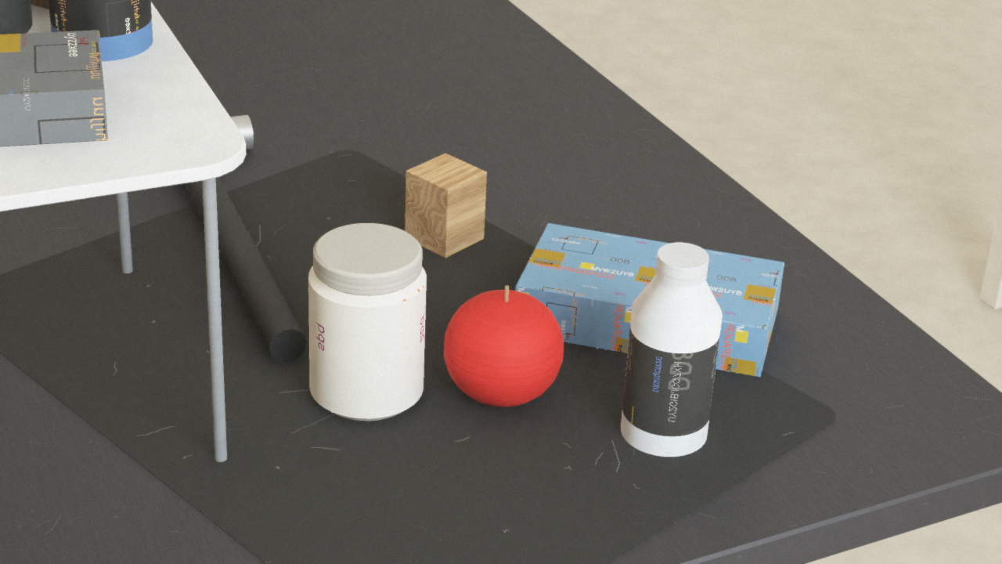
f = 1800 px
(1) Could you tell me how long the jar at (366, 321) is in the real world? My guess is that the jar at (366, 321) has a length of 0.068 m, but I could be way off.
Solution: 0.12 m.
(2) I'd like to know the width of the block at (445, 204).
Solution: 0.057 m.
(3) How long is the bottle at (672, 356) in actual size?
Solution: 0.132 m.
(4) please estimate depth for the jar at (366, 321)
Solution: 1.067 m.
